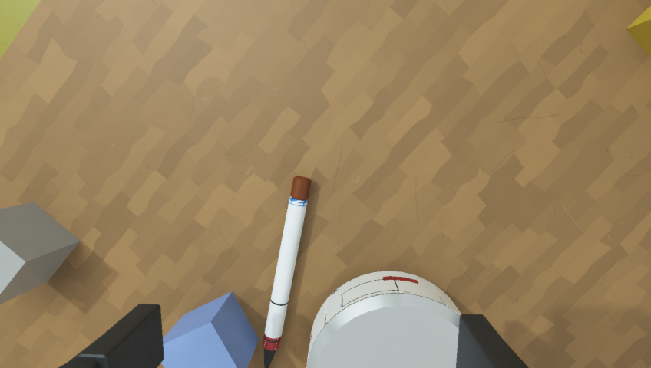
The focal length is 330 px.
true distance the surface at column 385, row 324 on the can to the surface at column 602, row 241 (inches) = 5
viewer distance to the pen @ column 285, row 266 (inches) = 6.8
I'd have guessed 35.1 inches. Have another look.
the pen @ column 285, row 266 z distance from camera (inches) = 6.8
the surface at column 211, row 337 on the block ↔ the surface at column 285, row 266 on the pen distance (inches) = 1.9
